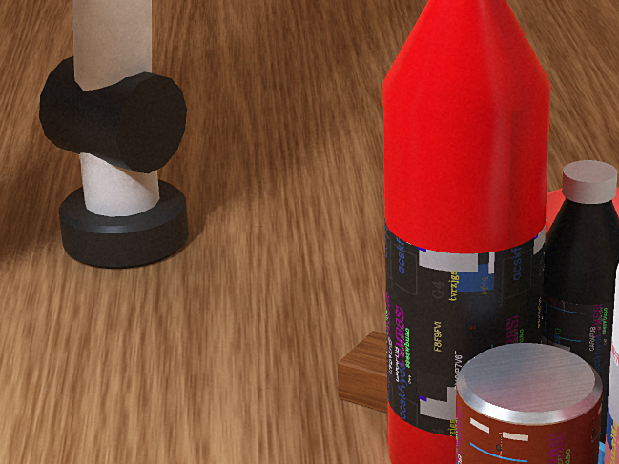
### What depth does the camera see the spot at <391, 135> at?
31.3 inches

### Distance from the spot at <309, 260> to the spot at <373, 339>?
6.8 inches

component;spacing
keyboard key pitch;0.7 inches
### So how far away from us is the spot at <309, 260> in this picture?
44.4 inches

